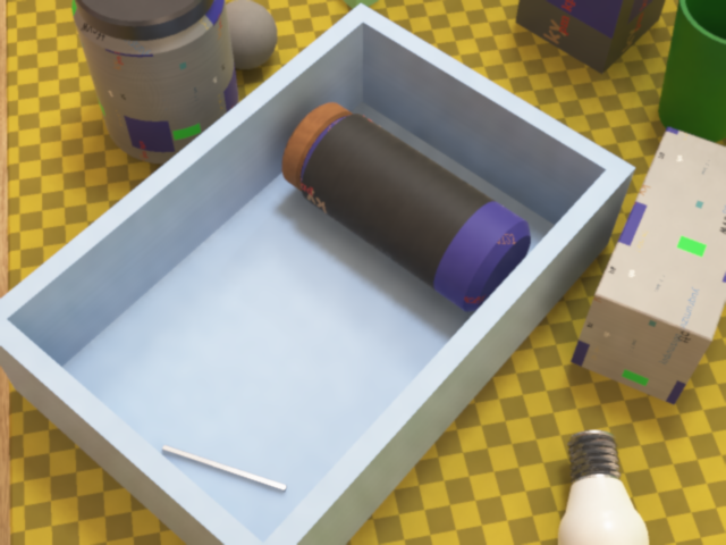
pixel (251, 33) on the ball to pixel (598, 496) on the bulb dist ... 0.369 m
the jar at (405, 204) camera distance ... 0.583 m
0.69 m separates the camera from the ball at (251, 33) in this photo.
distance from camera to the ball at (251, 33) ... 0.69 m
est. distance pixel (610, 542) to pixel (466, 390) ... 0.111 m
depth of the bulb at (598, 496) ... 0.518 m
